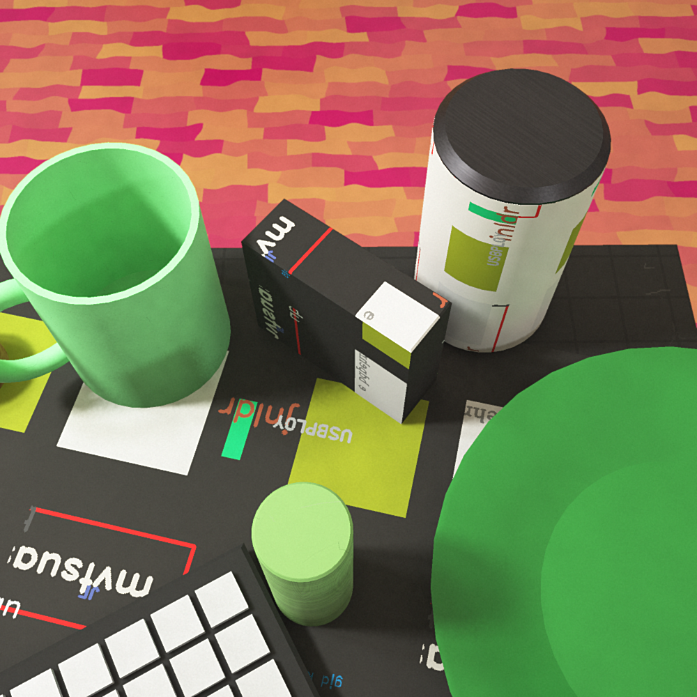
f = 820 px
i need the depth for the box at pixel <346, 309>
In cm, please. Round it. about 32 cm
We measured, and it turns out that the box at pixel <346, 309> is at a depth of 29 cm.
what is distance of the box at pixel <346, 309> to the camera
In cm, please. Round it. 29 cm
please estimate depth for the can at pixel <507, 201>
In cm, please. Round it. about 26 cm
